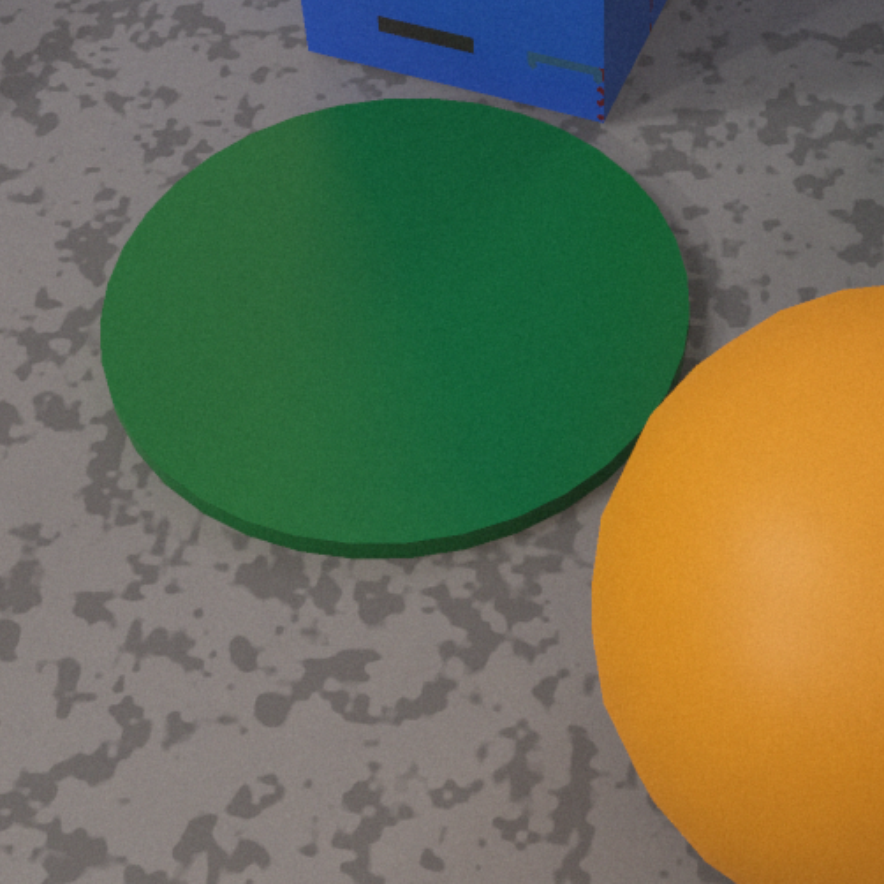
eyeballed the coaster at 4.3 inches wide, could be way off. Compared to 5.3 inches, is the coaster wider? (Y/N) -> N.
